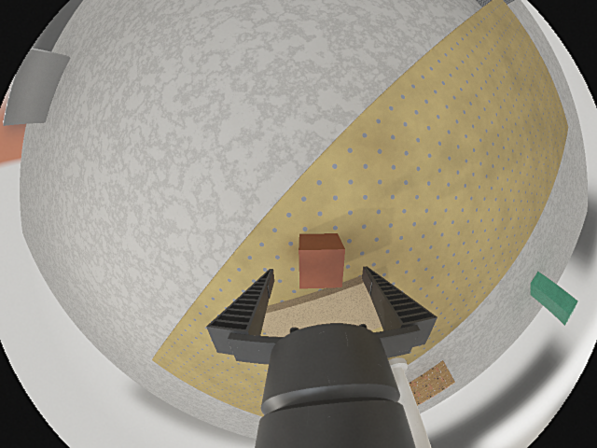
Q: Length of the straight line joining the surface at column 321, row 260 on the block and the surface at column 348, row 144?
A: 0.148 metres
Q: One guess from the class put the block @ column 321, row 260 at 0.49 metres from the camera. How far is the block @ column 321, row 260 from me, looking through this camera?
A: 0.224 metres
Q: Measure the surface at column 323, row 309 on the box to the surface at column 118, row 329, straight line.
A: 2.684 metres
